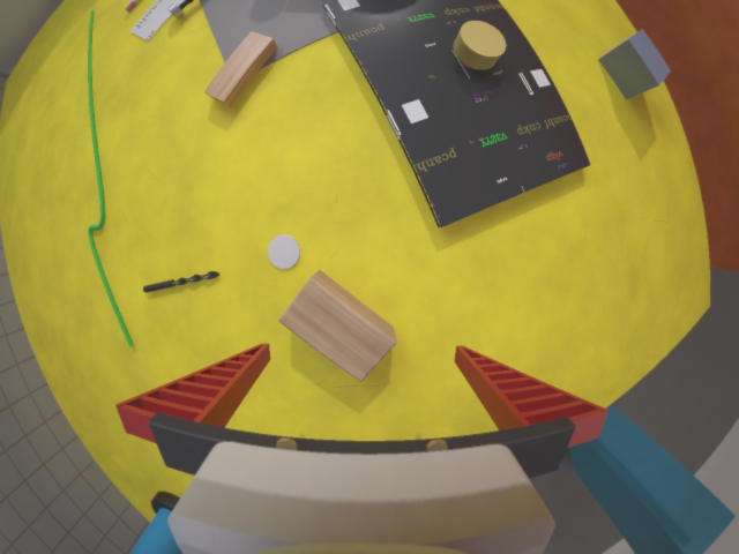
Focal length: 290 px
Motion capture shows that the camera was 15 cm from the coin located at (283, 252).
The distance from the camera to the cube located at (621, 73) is 11.6 cm.
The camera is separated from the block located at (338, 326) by 13.1 cm.
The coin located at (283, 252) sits 15 cm from the camera.
